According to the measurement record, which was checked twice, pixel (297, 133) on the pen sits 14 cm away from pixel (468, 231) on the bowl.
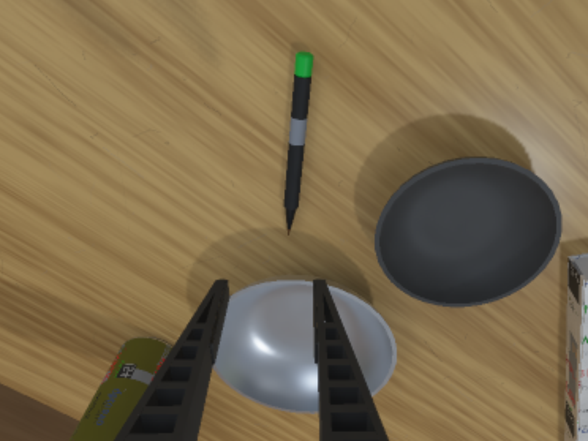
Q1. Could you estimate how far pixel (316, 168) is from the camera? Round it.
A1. Approx. 31 cm

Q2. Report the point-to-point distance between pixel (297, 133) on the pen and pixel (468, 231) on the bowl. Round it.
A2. 14 cm

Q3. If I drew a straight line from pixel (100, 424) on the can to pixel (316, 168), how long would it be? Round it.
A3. Approx. 25 cm

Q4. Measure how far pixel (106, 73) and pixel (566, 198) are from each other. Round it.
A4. Approx. 31 cm

